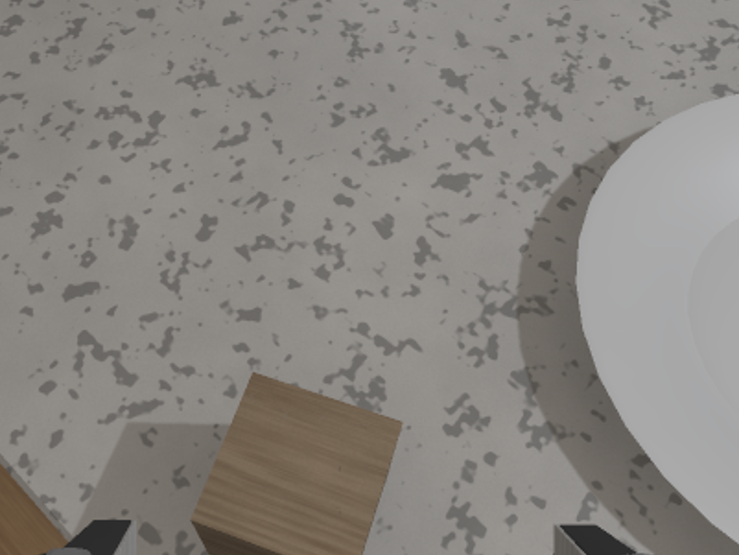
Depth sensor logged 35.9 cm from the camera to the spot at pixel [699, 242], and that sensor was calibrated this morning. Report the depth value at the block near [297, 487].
24.7 cm
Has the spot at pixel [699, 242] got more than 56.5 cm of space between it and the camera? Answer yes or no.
no
